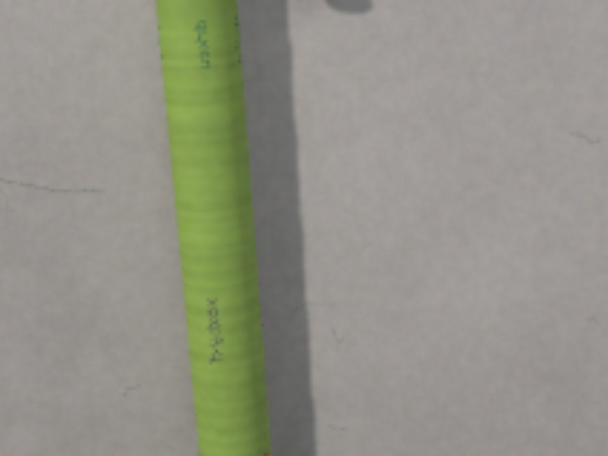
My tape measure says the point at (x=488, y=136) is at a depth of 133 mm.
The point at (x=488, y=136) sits 133 mm from the camera.
